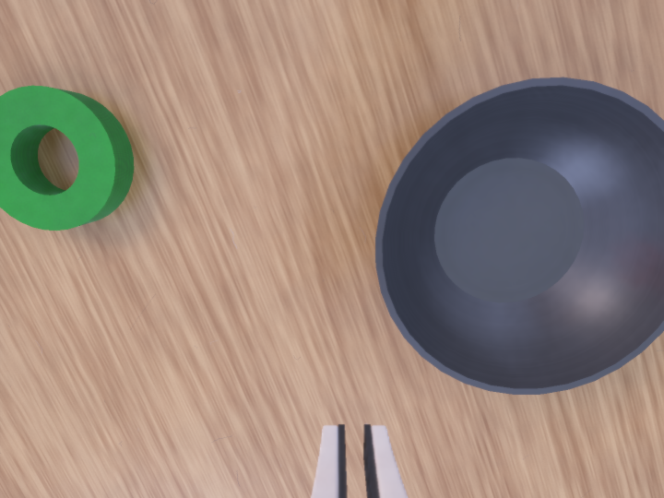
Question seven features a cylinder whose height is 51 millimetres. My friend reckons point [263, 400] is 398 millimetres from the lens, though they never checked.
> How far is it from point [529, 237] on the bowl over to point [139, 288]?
202 millimetres
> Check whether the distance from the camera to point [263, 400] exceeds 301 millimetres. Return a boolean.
False
